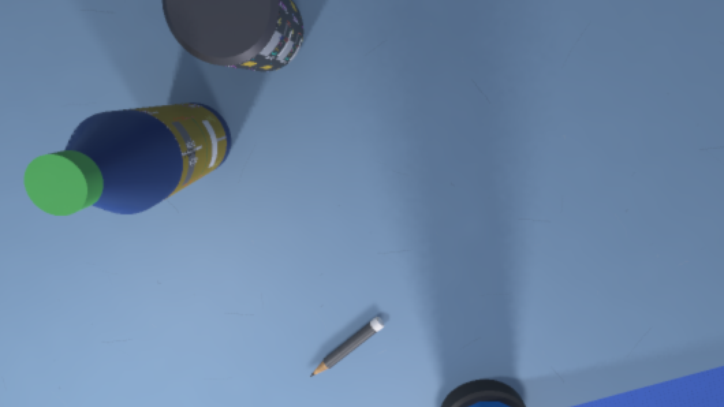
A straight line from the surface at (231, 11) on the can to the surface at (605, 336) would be 43.9 centimeters long.
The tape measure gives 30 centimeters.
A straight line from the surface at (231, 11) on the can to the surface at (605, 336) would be 30 centimeters long.
